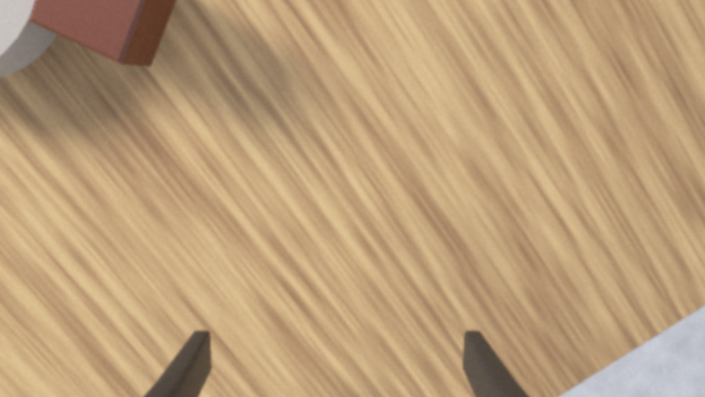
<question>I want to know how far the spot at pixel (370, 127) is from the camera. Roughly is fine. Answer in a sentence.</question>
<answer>The z-distance from the camera to the spot at pixel (370, 127) is 18 centimeters.</answer>
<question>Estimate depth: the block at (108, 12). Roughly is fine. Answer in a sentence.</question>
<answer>In camera coordinates, the block at (108, 12) has a depth of 15 centimeters.</answer>
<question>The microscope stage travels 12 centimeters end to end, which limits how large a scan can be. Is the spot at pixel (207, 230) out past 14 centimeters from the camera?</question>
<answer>Yes.</answer>
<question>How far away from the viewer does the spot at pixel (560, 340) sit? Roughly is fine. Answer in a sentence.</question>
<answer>The camera sees the spot at pixel (560, 340) at a depth of 20 centimeters.</answer>
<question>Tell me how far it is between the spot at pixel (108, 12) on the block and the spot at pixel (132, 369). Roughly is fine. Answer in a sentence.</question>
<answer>In the real scene, the spot at pixel (108, 12) on the block and the spot at pixel (132, 369) are separated by 12 centimeters, point to point.</answer>
